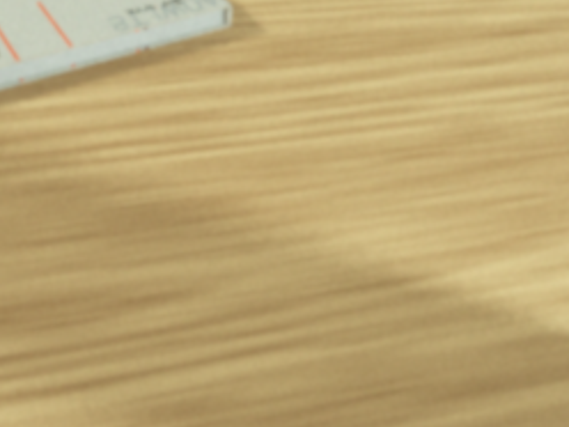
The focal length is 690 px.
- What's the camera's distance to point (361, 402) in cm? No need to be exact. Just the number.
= 18
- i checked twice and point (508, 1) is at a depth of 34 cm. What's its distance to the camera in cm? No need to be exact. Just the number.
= 34
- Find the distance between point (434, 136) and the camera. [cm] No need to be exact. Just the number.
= 26
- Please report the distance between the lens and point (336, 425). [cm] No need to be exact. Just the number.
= 18
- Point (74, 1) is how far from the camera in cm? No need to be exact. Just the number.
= 28
